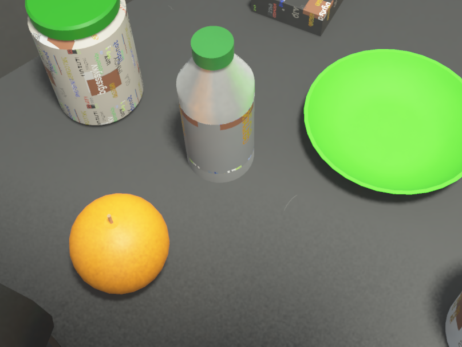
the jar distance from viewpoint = 0.5 meters
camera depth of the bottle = 0.47 meters
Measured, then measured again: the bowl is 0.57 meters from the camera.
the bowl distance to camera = 0.57 meters
